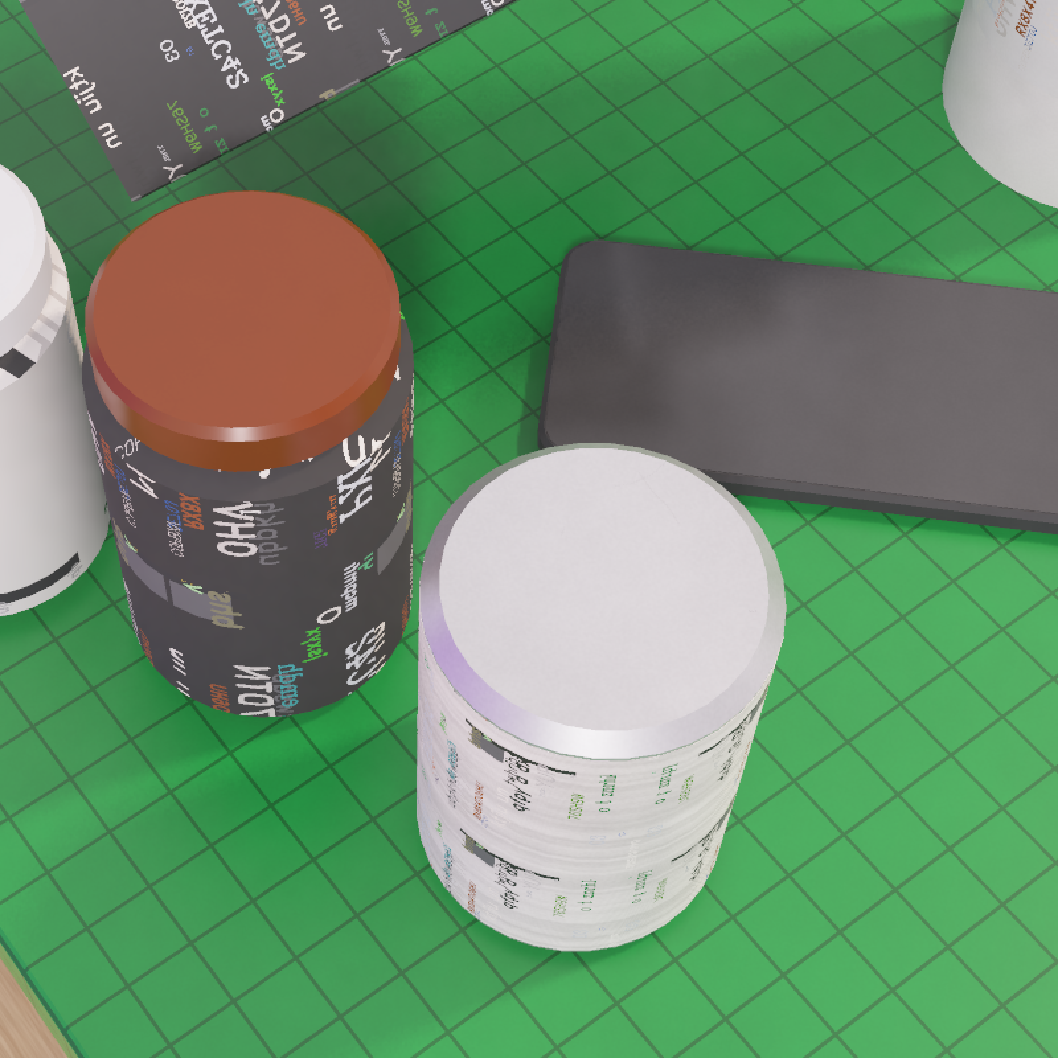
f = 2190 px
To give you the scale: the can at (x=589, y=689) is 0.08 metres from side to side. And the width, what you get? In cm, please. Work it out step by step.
Actual size ~ 8.0 cm (as stated)
So the width is 8.0 cm.
